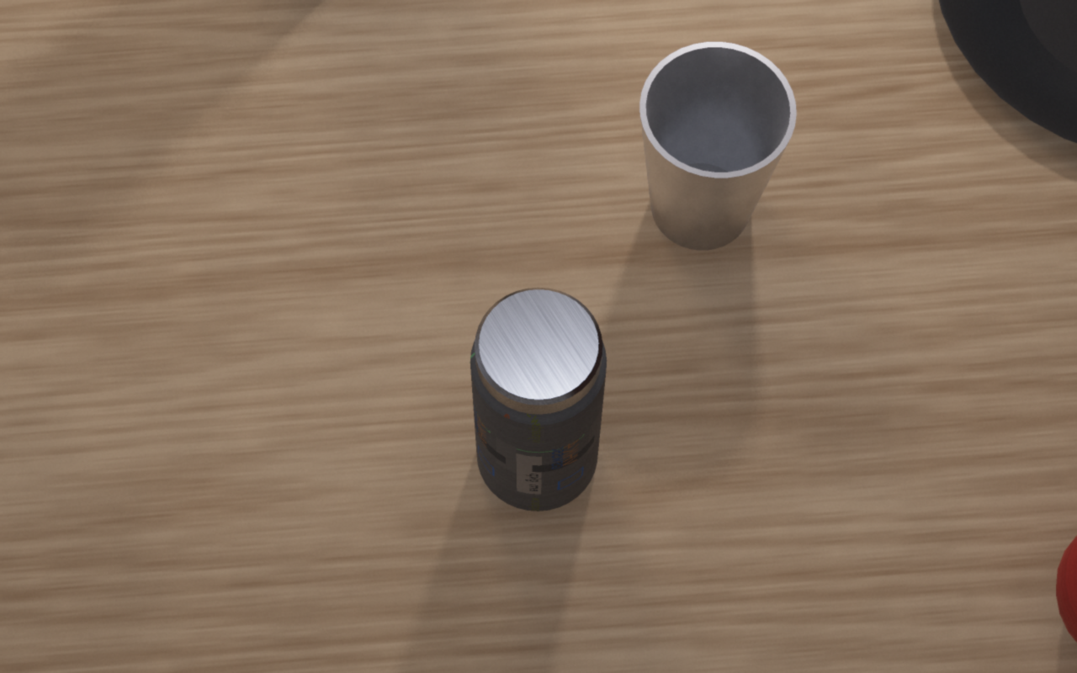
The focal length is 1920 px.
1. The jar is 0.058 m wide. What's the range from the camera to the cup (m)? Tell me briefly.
1.014 m from the camera.
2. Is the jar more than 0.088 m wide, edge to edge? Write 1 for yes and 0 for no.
0
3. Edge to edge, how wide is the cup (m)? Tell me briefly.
0.072 m wide.
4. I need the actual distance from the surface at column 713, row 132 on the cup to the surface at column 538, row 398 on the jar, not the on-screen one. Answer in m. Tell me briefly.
Straight line: 0.246 m.
